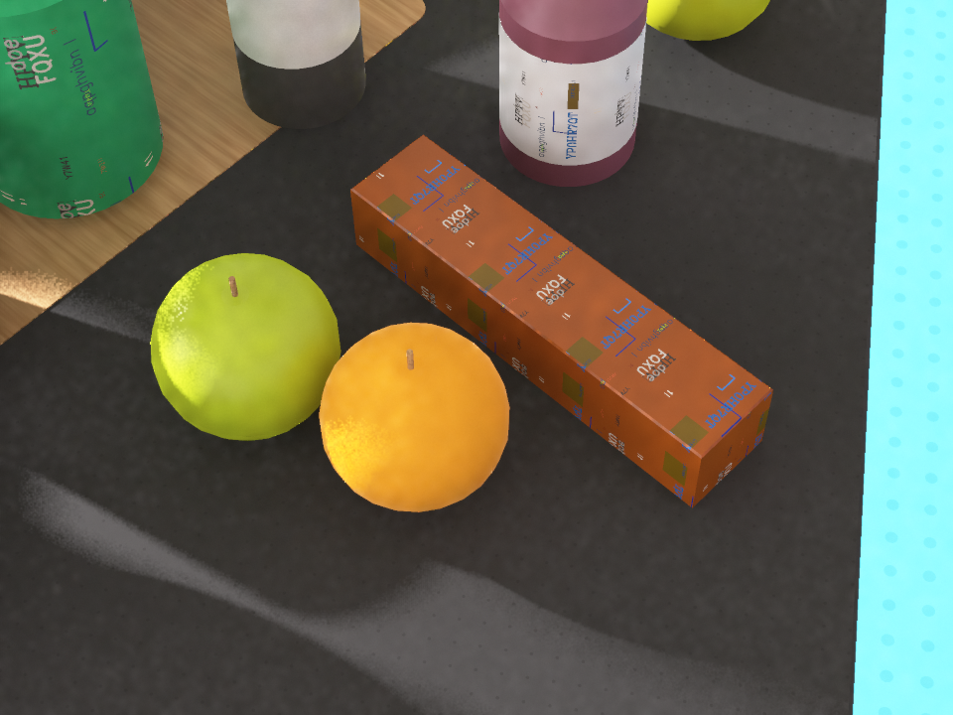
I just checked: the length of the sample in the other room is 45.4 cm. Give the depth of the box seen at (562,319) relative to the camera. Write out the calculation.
Real span ≈ 5.7 cm
Edge pixels: (514, 367), (597, 262)
Span in the image = sqrt((597 - 514)^2 + (367 - 262)^2) = 134 px
Focal length ≈ 1710 px
Depth = focal length * real span / span in the image = 1710 * 5.7 / 134 = 72.7 cm
